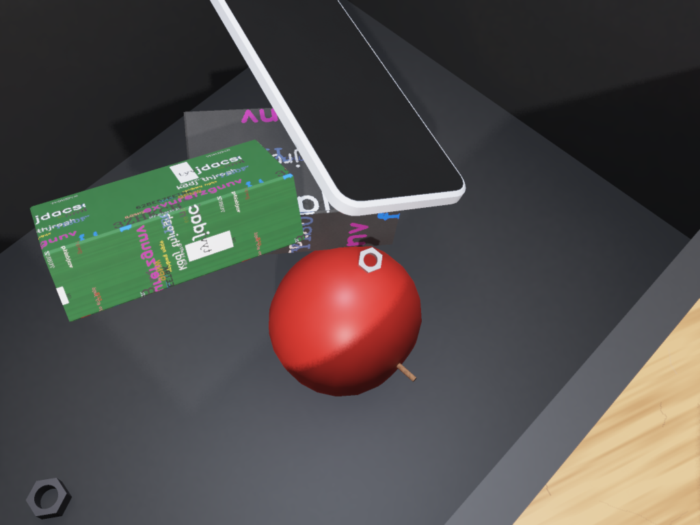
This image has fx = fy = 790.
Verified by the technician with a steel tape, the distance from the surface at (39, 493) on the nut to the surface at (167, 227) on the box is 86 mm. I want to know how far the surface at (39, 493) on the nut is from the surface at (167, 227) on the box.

86 mm

